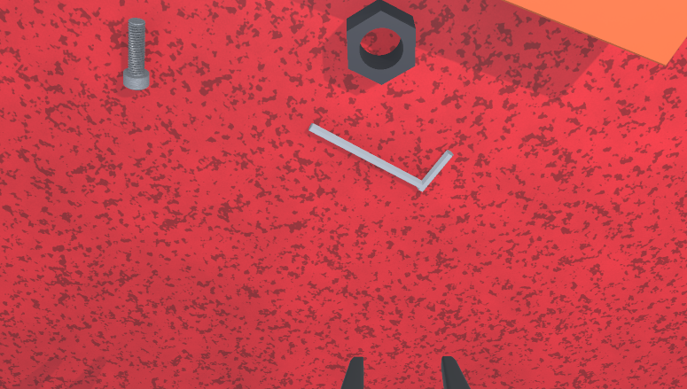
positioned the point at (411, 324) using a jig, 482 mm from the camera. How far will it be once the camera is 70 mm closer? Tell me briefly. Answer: Going by the figure you gave, it's 412 mm.
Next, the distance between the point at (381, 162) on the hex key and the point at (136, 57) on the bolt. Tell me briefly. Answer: I get 154 mm.
